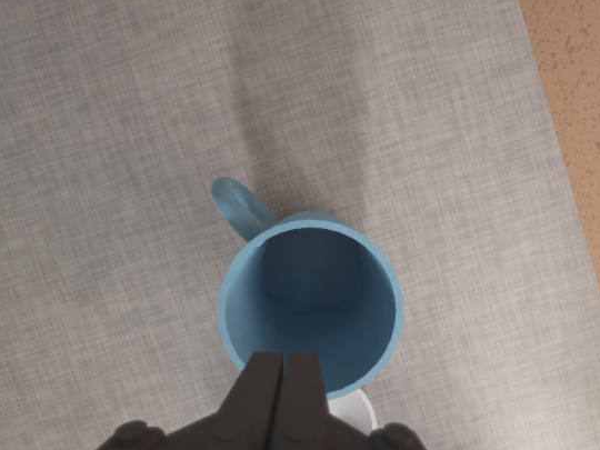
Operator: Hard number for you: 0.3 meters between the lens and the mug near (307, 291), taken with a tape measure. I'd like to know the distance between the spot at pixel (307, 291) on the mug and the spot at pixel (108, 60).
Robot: Approx. 0.257 meters.
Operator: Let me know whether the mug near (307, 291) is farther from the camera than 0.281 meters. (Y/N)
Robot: Y.
